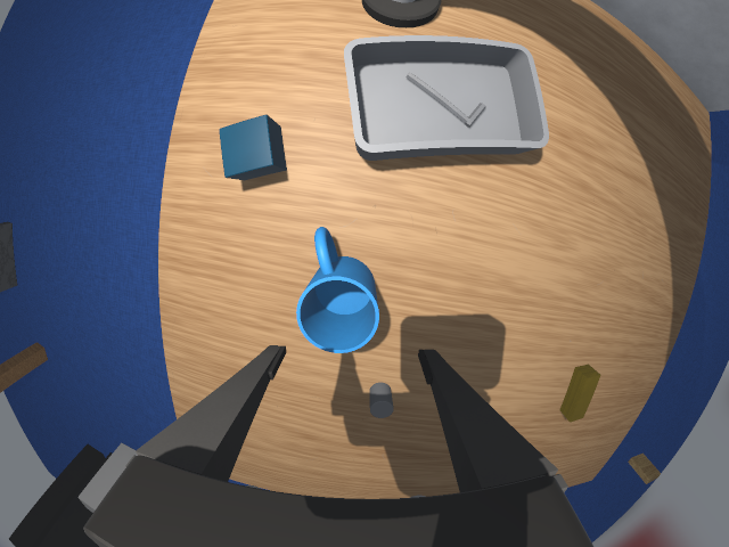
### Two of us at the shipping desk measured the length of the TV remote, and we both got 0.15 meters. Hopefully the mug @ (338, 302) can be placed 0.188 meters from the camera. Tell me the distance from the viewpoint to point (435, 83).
0.252 meters

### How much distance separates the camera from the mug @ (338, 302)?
0.309 meters

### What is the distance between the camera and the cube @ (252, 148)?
0.227 meters

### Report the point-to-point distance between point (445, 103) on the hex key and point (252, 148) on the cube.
0.195 meters

